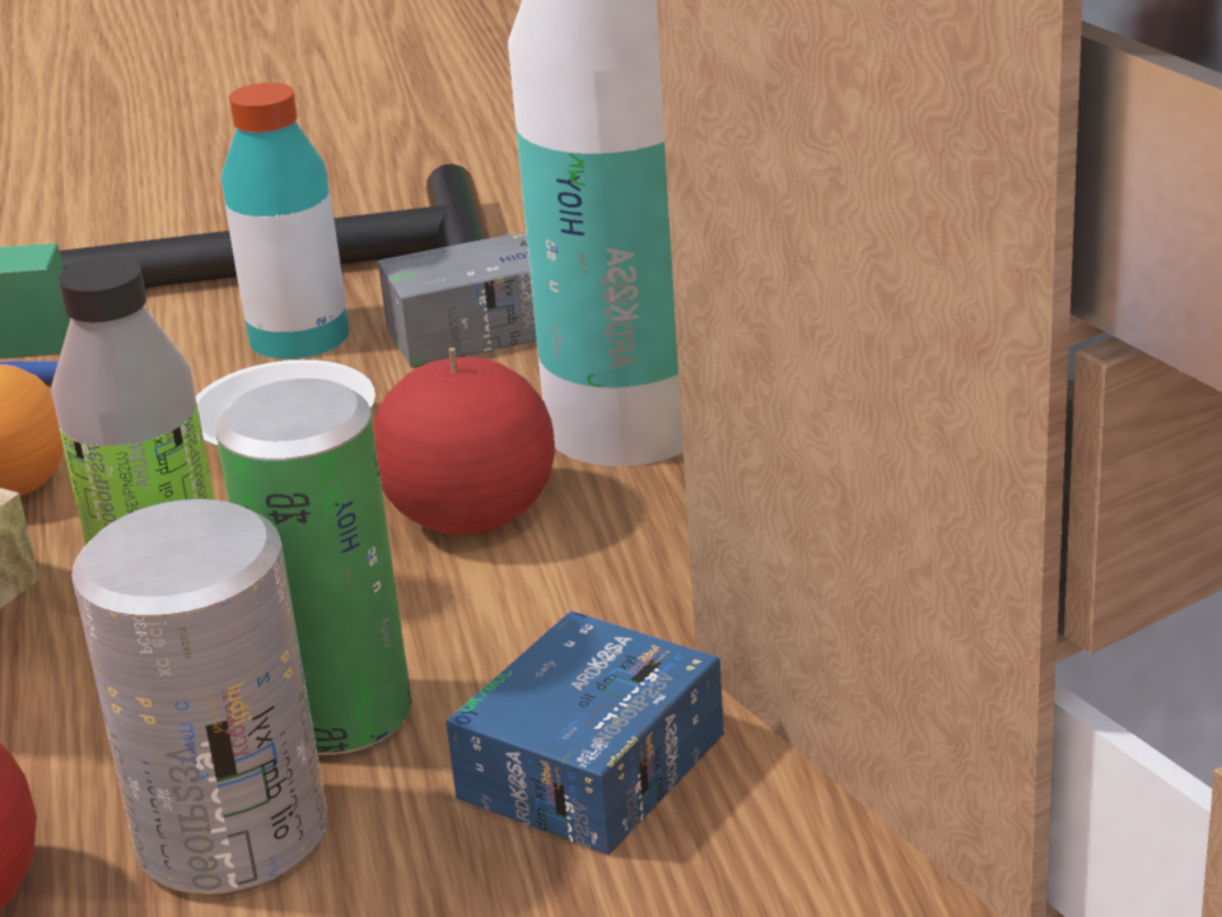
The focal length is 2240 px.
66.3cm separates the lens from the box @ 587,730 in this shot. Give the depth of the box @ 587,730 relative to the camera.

66.3cm

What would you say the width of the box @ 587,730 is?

6.8cm

